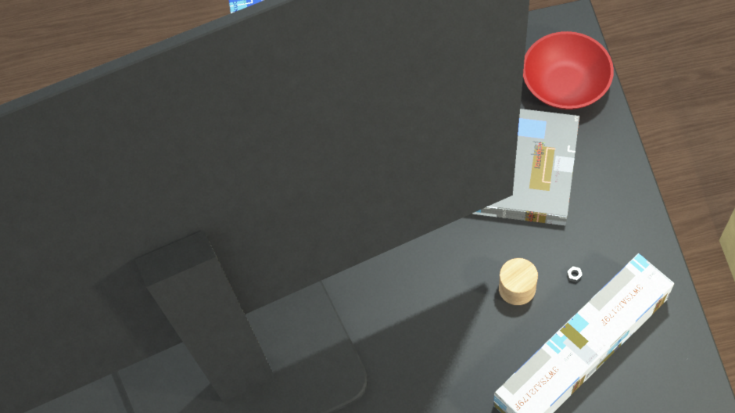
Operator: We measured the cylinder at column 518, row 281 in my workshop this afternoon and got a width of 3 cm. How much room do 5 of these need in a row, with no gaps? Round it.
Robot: 15 cm
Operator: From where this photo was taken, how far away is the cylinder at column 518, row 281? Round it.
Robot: ~88 cm
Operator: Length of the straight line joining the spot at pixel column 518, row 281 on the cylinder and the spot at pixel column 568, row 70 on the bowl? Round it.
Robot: ~23 cm
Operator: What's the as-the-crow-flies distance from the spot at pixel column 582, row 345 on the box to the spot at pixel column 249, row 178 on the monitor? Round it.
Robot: ~32 cm
